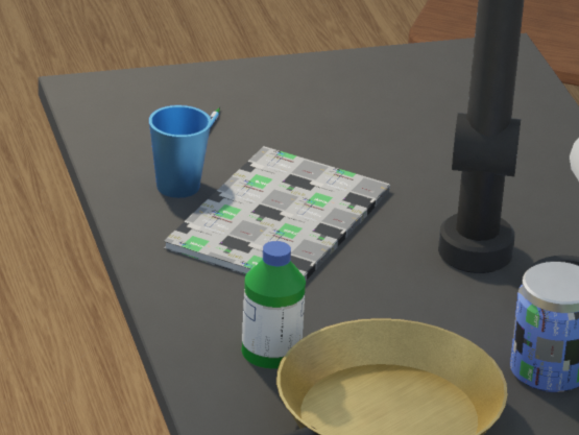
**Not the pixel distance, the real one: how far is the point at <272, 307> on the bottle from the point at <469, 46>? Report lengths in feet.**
~2.6 feet

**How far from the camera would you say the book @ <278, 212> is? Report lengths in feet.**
~10.2 feet

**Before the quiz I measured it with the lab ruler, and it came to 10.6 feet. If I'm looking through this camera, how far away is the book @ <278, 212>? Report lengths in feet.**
10.6 feet

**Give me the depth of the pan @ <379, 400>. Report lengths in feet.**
~9.6 feet

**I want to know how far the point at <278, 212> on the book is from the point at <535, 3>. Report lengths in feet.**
~5.1 feet

